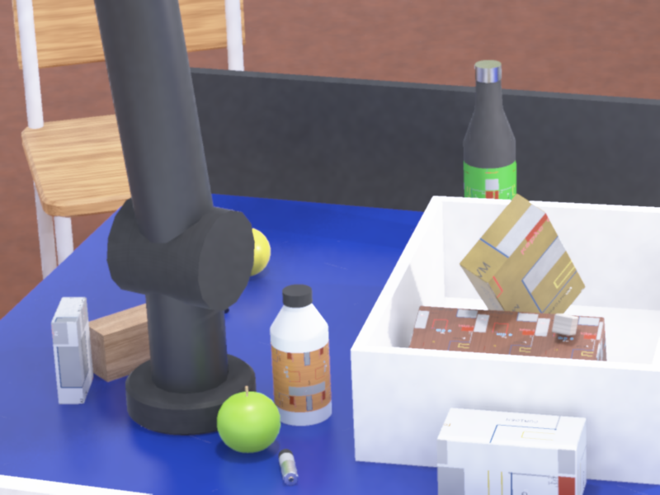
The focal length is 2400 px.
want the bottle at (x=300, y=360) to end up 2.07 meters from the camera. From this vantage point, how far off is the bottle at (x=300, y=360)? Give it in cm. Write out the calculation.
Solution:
Actual size ≈ 5.7 cm
Opposite edges: (271, 356), (328, 353)
Size in the image = √((328 − 271)² + (356 − 353)²) = 57 px
Depth = focal length × actual size / size in the image = 2400 × 5.7 / 57 = 240.0 cm
